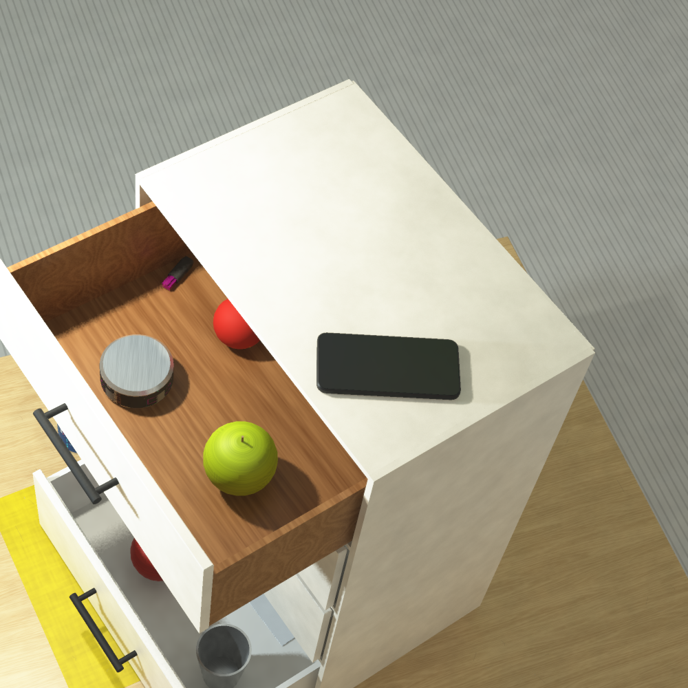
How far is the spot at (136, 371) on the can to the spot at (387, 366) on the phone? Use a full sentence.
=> Measured in 3D, the distance from the spot at (136, 371) on the can to the spot at (387, 366) on the phone is 0.31 m.
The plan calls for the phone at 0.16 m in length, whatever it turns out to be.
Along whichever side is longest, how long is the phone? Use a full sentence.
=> The overall length of the phone works out to 0.15 m.
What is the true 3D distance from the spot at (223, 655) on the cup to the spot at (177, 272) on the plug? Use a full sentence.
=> From the spot at (223, 655) on the cup to the spot at (177, 272) on the plug it is 0.59 m.
